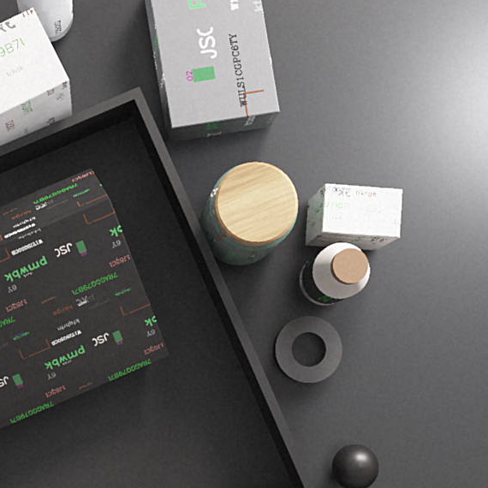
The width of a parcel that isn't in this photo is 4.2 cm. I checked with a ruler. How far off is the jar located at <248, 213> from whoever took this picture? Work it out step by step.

Physical size ≈ 7.2 cm
Opposite edges: (216, 182), (277, 243)
Size in pixels = √((277 − 216)² + (243 − 182)²) = 86 px
Focal length ≈ 1270 px
Distance from the camera = focal length × physical size / size in pixels = 1270 × 7.2 / 86 = 106.3 cm
